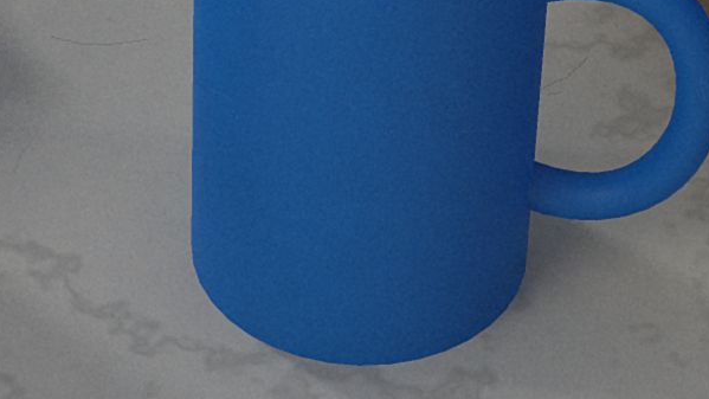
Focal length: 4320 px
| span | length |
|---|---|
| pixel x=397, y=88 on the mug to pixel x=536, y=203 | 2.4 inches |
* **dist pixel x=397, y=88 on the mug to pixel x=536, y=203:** 2.4 inches
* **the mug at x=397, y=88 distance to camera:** 31.2 inches
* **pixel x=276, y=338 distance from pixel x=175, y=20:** 4 inches
